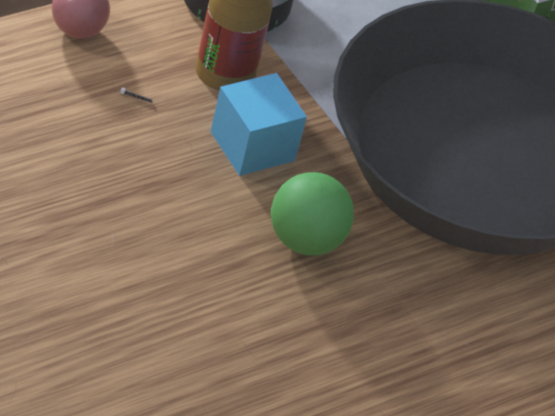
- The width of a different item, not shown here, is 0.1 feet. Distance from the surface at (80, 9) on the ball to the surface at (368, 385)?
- 1.2 feet
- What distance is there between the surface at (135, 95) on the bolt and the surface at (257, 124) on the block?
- 0.4 feet
